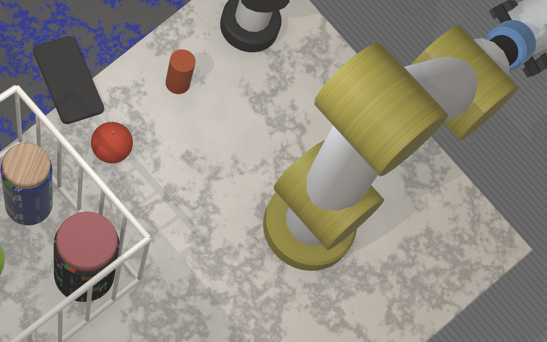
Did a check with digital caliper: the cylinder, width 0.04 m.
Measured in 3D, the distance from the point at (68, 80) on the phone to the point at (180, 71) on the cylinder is 0.19 m.
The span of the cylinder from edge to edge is 0.04 m.
